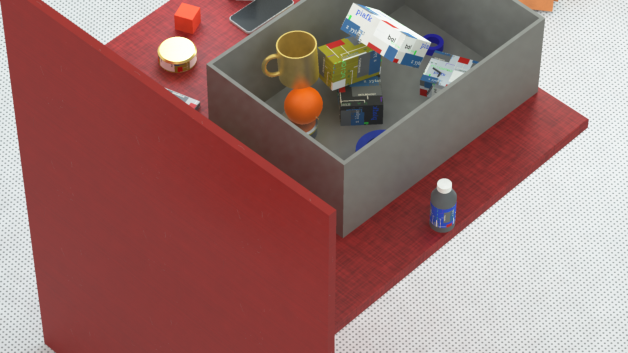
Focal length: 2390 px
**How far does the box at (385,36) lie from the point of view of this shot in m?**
4.96 meters

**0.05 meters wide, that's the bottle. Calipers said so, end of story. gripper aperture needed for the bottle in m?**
0.05 meters

